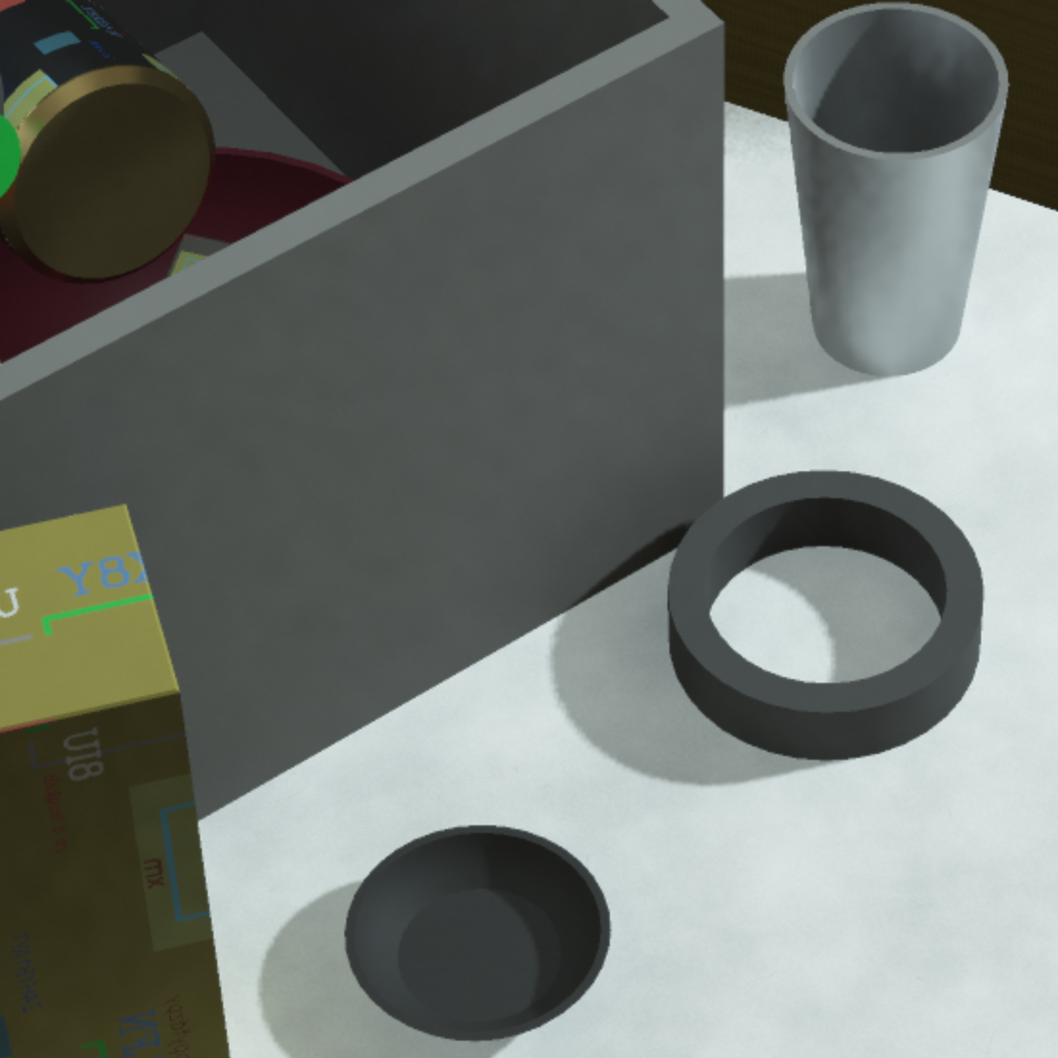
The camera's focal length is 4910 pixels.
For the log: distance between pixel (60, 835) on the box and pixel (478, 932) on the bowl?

0.2 m

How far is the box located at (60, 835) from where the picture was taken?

1.31 m

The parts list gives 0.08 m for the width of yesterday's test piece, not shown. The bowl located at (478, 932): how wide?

0.08 m

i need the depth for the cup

1.55 m

